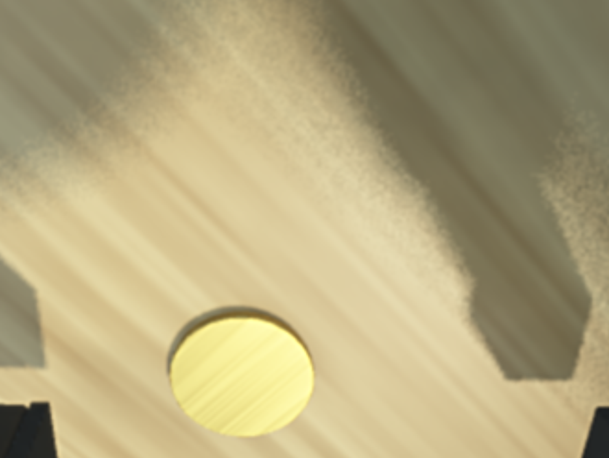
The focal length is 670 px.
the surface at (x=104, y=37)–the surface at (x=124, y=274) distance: 0.032 m
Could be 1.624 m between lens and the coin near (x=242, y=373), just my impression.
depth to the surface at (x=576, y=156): 0.089 m
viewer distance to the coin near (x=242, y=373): 0.097 m
